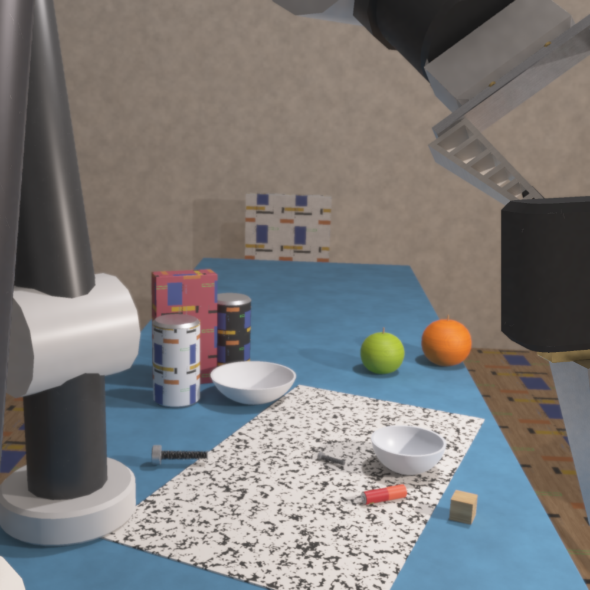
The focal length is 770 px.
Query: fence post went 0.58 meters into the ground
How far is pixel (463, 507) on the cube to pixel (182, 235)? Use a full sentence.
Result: The direct distance between pixel (463, 507) on the cube and pixel (182, 235) works out to 3.438 meters.
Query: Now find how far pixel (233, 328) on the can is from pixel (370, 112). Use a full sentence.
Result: The segment joining pixel (233, 328) on the can and pixel (370, 112) has a length of 2.913 meters.
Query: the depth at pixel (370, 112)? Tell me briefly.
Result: The camera sees pixel (370, 112) at a depth of 3.898 meters.
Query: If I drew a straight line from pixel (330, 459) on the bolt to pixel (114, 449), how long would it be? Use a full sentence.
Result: Measured point to point, pixel (330, 459) on the bolt and pixel (114, 449) are 0.265 meters apart.
